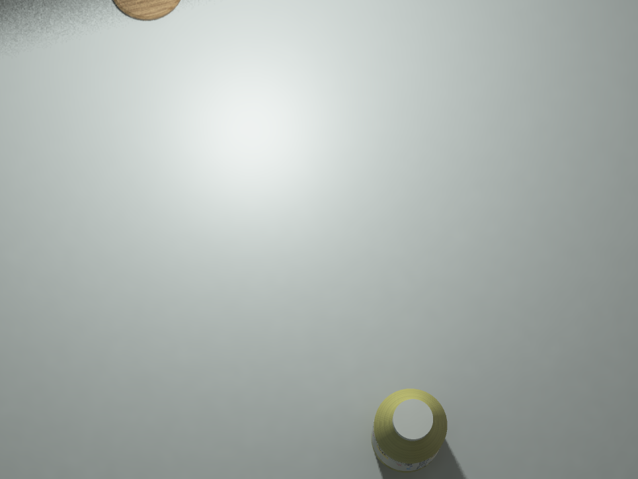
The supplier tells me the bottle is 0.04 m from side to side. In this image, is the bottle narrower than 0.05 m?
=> yes
